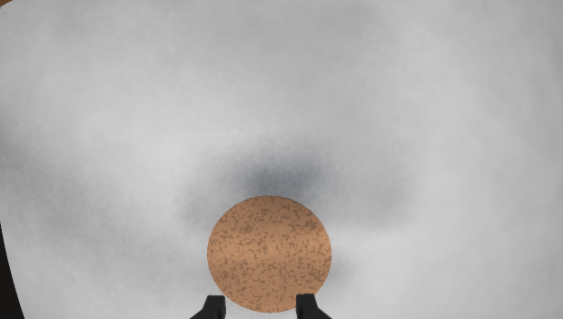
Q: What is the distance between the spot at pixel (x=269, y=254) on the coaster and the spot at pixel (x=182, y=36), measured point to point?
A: 198 mm.
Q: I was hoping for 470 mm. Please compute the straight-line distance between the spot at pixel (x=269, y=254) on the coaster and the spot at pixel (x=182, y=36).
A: 198 mm.
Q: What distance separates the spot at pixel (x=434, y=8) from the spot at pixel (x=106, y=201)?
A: 350 mm.
